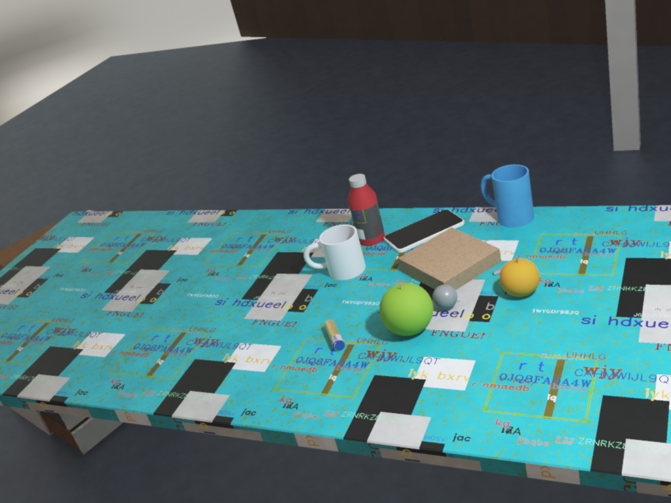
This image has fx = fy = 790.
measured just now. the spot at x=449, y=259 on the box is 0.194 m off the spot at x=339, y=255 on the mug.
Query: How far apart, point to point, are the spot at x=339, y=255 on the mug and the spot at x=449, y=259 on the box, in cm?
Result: 19.4
